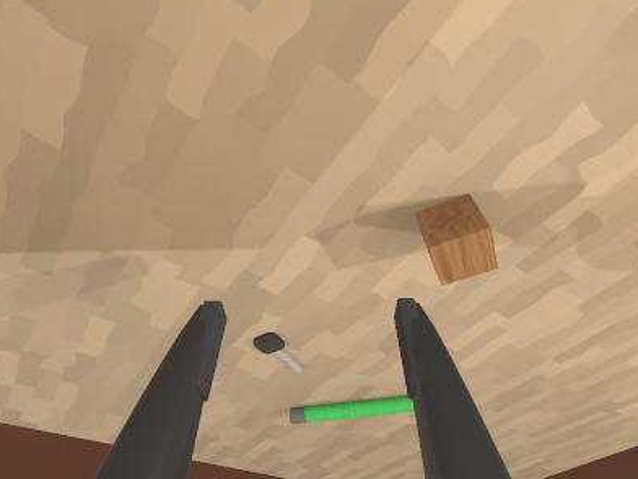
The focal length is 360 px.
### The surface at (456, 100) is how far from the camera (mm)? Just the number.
155

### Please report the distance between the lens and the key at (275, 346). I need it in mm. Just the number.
261

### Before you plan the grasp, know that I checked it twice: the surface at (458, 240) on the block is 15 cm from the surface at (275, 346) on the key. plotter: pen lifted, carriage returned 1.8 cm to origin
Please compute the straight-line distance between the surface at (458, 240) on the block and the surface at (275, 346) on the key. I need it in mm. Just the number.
150

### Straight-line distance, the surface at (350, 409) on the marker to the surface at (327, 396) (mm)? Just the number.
22

